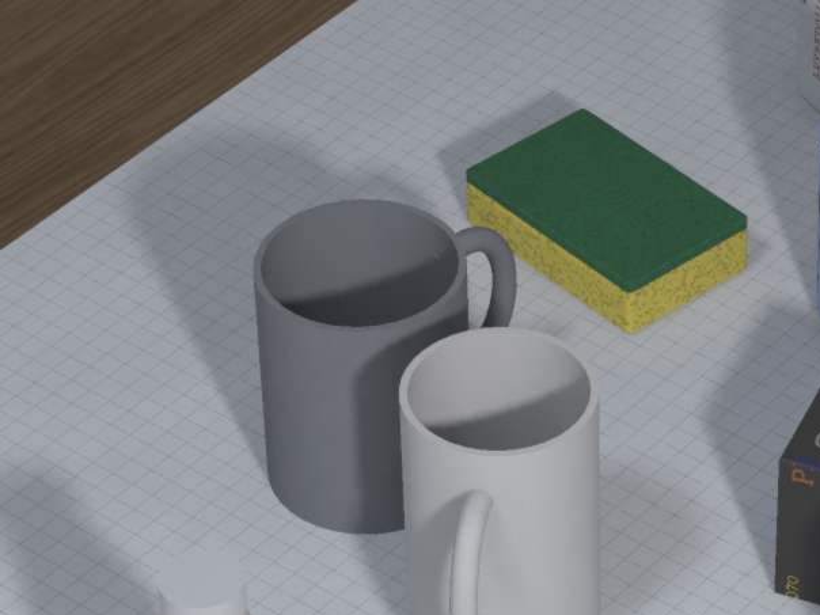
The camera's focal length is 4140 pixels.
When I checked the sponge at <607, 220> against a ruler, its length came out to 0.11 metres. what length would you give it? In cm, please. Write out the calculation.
Real span = 11.0 cm (your figure)
So the length is 11.0 cm.
